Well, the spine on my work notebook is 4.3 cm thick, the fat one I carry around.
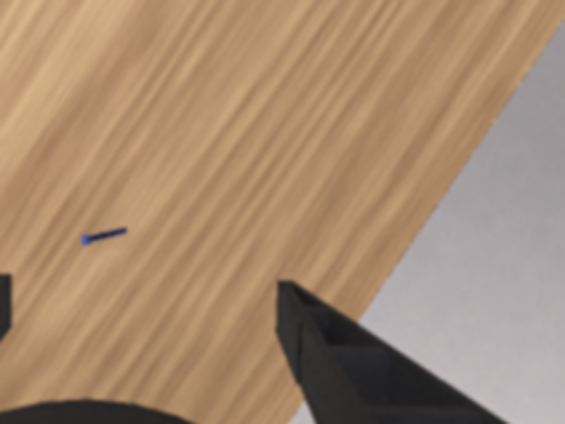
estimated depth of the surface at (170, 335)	29.3 cm
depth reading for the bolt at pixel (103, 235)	26.6 cm
